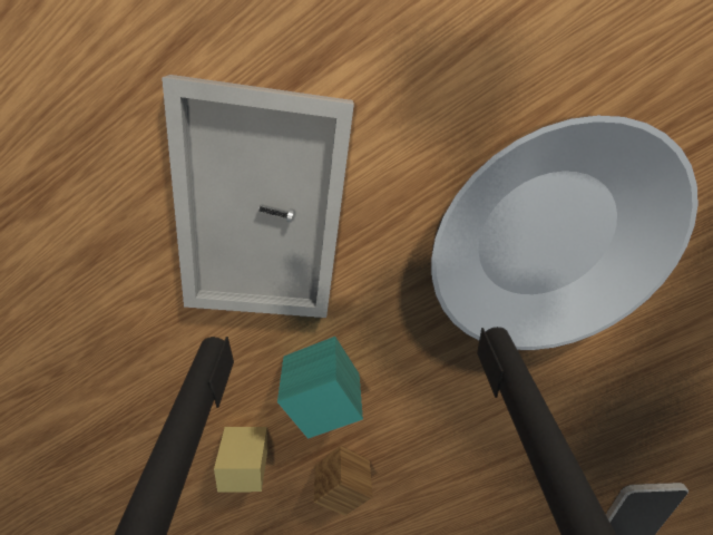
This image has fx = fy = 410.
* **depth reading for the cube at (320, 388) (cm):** 26
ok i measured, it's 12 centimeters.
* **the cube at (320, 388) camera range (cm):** 12
